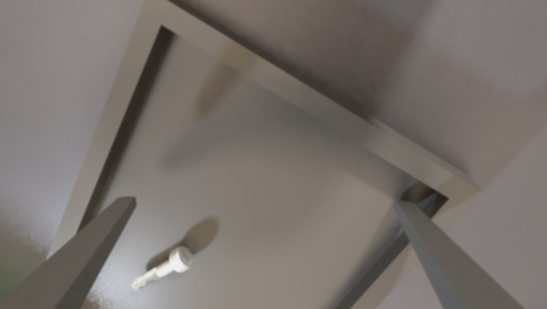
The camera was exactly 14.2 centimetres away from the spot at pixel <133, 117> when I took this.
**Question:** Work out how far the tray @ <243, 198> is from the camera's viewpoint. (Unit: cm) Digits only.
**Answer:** 14.7

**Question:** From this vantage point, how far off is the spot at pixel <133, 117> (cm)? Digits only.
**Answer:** 14.2

